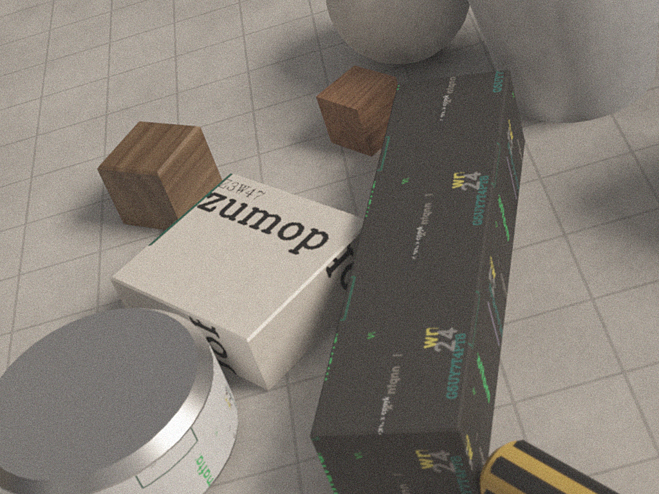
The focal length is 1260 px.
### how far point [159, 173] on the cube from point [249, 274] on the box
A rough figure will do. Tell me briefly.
Looks like 8cm.

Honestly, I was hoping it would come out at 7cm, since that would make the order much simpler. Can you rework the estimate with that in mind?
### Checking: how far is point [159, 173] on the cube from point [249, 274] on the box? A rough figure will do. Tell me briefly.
Close to 8cm.

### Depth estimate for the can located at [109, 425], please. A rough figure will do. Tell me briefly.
The can located at [109, 425] sits about 41cm away.

